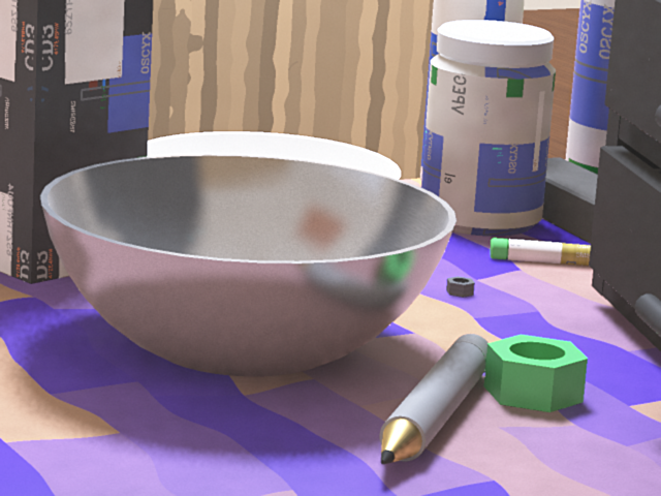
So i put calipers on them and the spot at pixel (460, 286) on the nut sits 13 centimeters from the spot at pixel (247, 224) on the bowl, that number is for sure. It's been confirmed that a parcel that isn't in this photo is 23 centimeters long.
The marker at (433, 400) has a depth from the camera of 98.2 centimeters.
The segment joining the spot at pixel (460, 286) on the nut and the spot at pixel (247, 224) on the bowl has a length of 13 centimeters.
